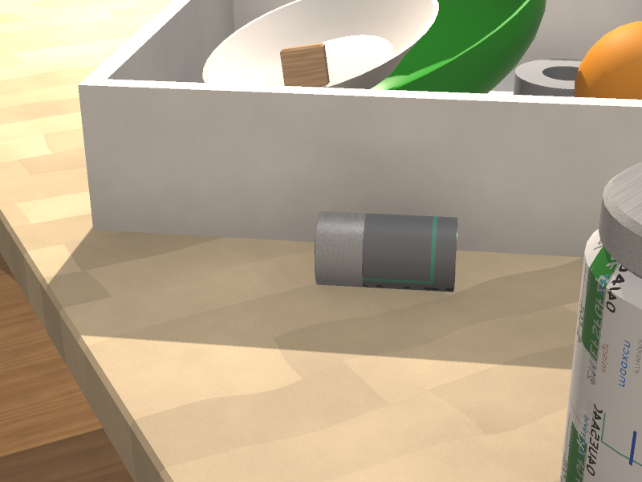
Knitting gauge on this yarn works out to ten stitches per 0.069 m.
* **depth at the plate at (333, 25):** 0.686 m
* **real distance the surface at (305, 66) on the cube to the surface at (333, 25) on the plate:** 0.112 m
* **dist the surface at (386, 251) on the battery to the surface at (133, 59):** 0.183 m
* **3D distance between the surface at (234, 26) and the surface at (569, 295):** 0.396 m
